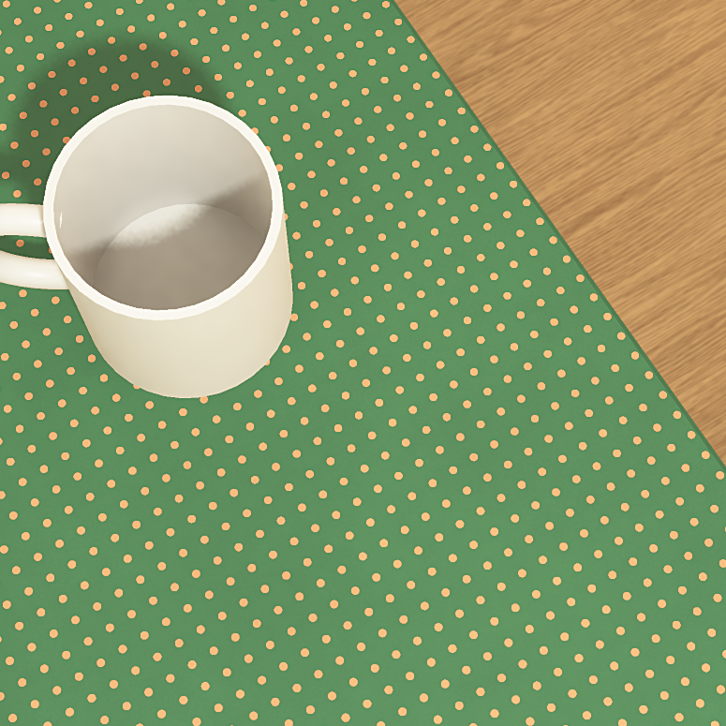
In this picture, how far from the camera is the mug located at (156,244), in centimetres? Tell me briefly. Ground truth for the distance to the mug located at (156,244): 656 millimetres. No need to estimate: it's 65.6 cm.
